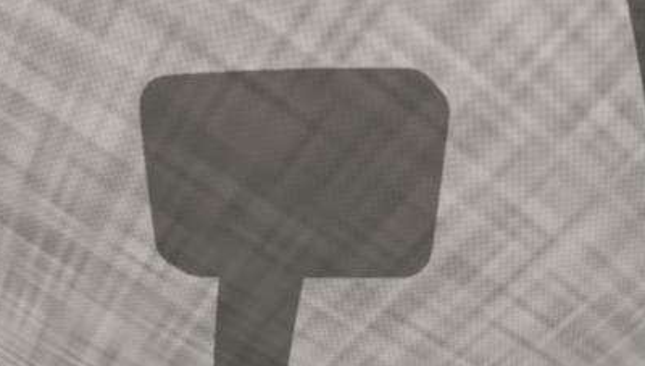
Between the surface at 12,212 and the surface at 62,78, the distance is 3 cm.
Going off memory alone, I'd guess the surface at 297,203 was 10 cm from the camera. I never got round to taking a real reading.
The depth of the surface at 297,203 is 9.4 cm.
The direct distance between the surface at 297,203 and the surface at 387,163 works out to 1.6 cm.
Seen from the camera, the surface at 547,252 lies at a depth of 9.4 cm.
